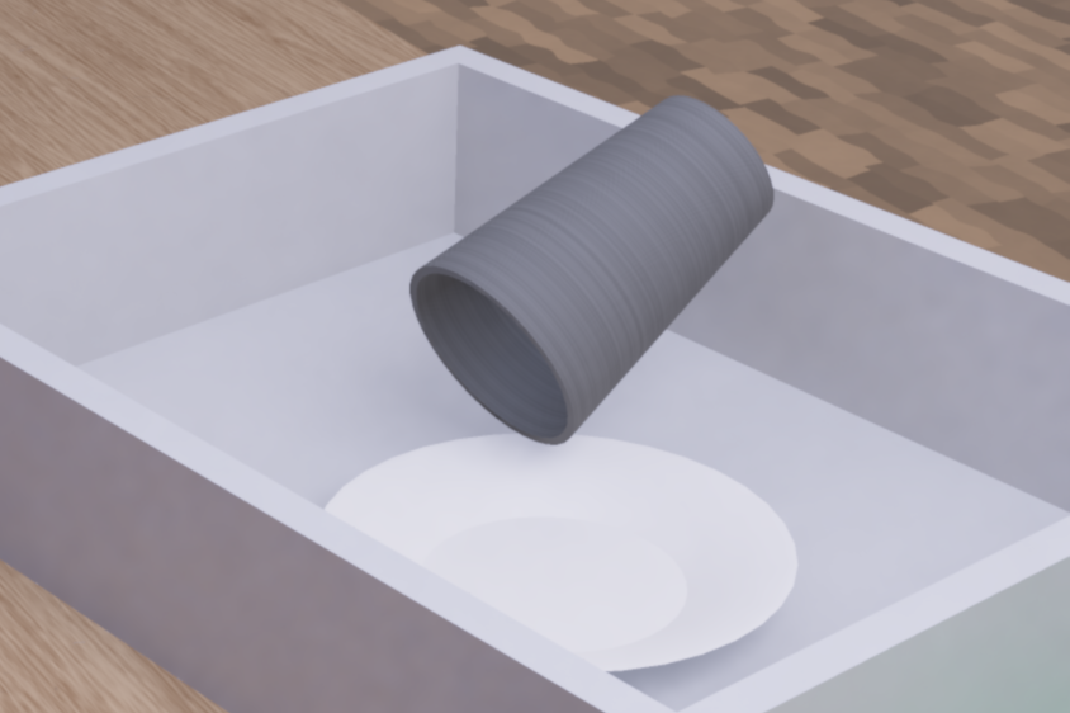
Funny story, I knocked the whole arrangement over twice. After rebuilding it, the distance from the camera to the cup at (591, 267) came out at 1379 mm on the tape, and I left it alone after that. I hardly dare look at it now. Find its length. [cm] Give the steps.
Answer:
Depth ~ 137.9 cm, as given
Opposite edges: (464, 387), (710, 107)
Apparent size = sqrt((710 - 464)**2 + (387 - 107)**2) = 373 px
Focal length ~ 3090 px
Actual size = depth * apparent size / focal length = 137.9 * 373 / 3090 = 16.6 cm
